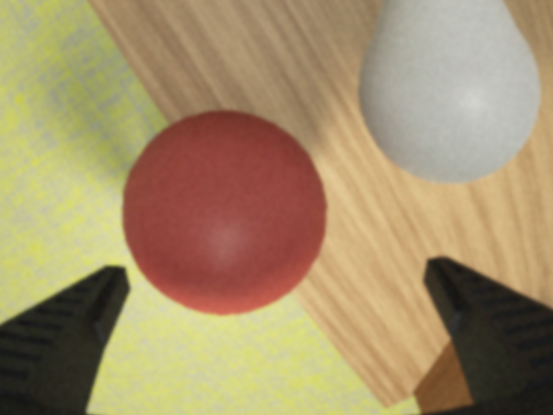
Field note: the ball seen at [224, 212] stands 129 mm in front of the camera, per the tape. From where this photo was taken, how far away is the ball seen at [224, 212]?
129 mm
